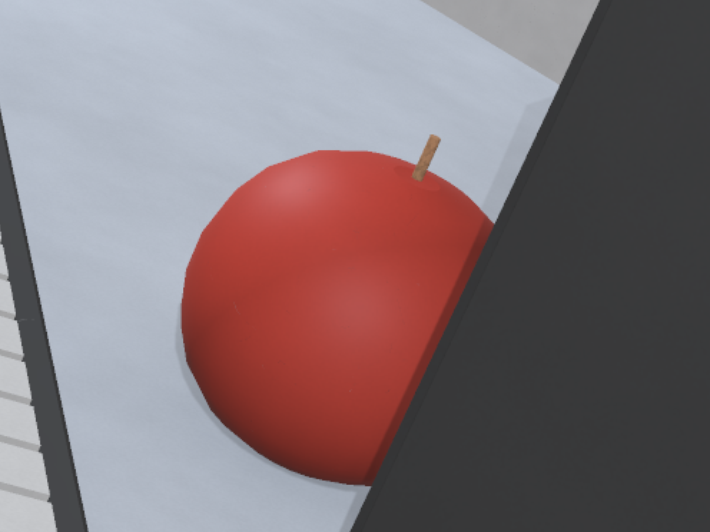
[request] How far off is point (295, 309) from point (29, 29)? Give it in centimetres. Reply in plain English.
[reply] roughly 26.7 cm
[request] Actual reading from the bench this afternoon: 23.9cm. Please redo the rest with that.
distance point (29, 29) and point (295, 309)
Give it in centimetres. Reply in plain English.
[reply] It comes to 23.9 cm.
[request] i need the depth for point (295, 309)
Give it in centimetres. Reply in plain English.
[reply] That's 50.4 cm.
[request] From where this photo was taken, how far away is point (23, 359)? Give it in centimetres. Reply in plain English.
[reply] Depth: 50.3 cm.
